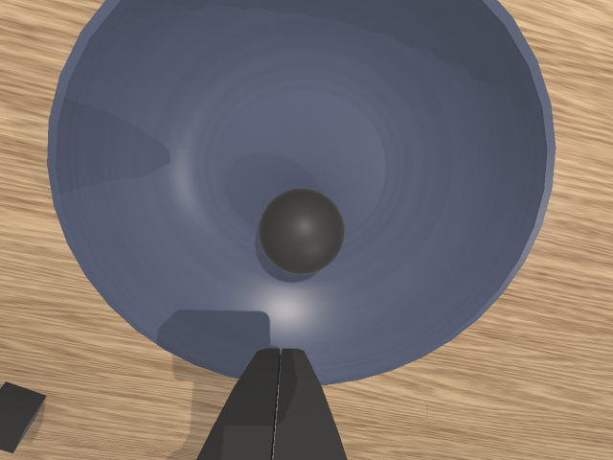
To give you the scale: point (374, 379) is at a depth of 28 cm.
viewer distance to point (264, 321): 22.2 cm.
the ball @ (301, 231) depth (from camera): 17.5 cm.
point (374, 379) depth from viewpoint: 28 cm.
